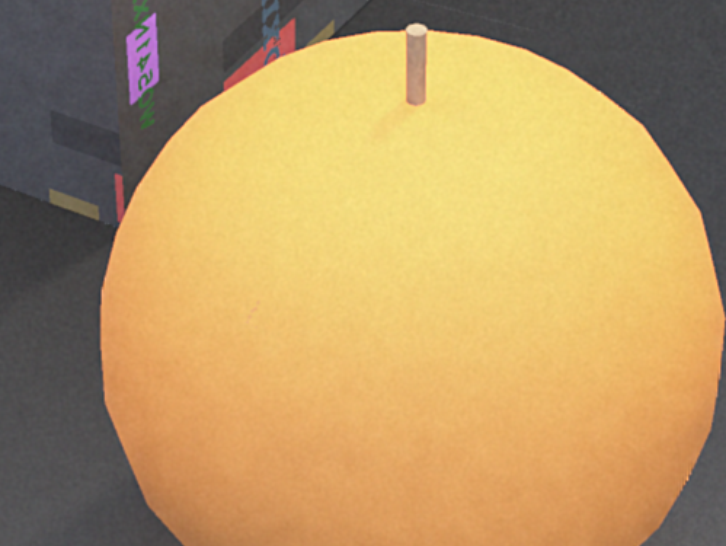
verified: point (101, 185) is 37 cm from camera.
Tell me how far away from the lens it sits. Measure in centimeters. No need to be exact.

37 cm

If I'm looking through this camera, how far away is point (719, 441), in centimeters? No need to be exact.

34 cm

